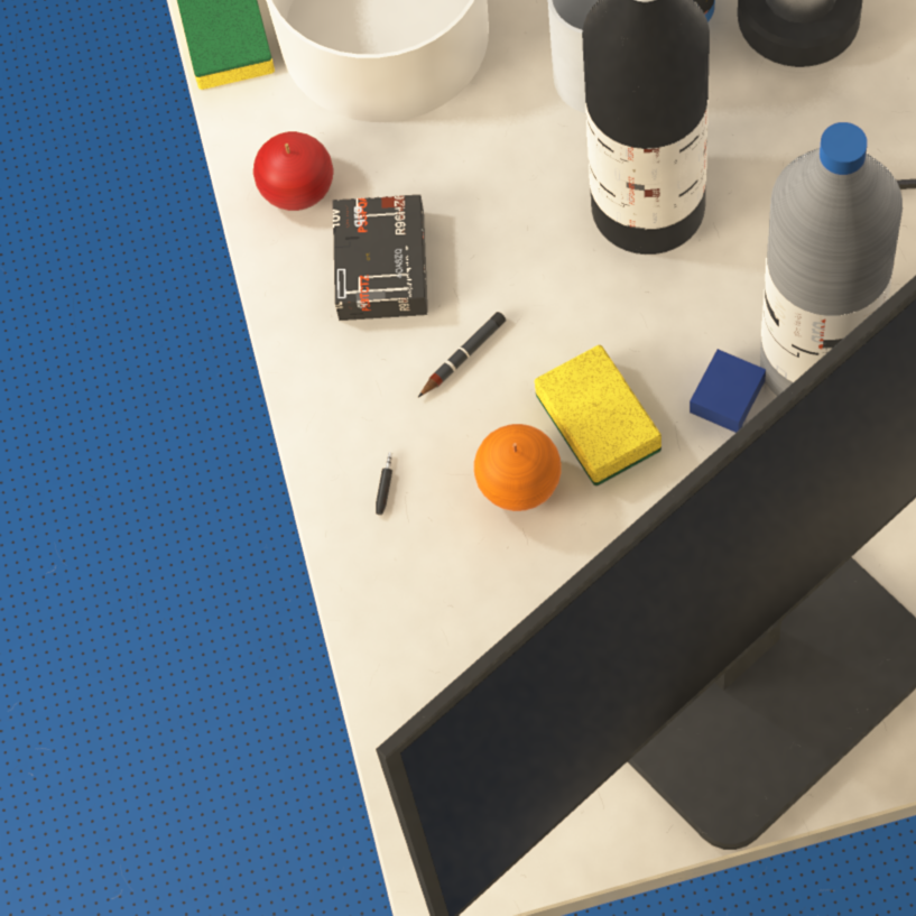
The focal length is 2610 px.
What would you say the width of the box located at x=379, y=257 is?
0.07 m
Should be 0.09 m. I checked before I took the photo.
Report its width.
0.09 m
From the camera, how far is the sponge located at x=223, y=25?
2.71 m
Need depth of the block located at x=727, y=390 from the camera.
2.54 m
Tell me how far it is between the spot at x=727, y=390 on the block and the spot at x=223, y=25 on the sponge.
0.67 m
